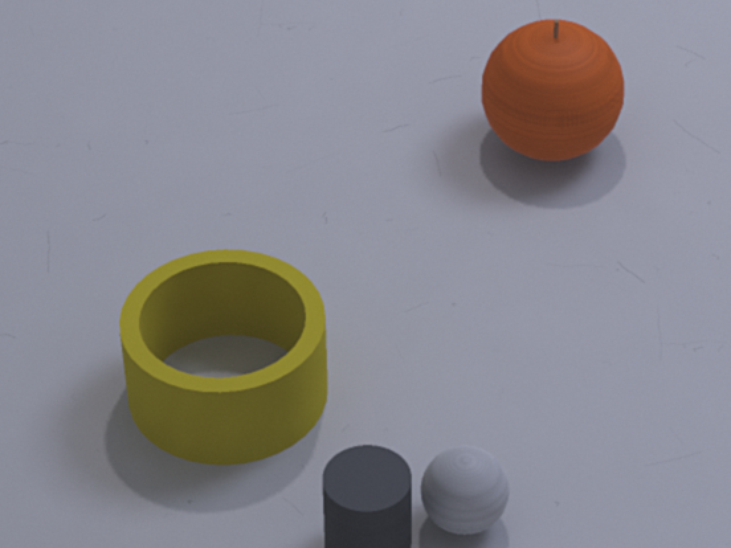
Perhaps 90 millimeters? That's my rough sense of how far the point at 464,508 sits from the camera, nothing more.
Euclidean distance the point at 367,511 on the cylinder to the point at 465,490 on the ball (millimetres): 48
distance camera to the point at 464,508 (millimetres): 996
